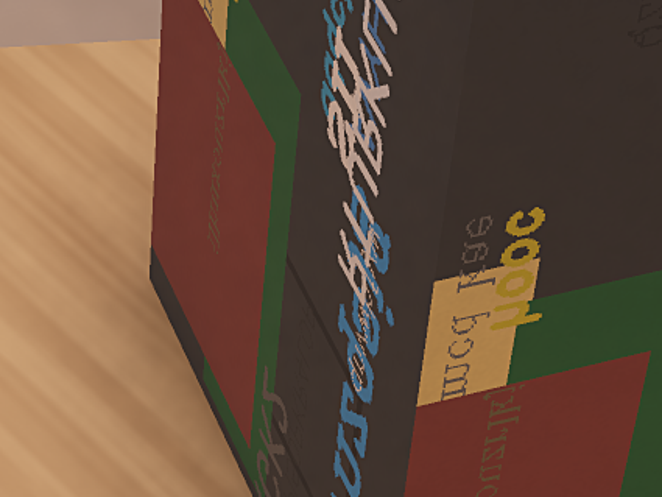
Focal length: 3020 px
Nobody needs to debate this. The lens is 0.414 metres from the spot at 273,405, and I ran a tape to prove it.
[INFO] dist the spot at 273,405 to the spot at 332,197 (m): 0.052
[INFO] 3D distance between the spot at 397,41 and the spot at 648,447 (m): 0.072
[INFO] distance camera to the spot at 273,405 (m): 0.414
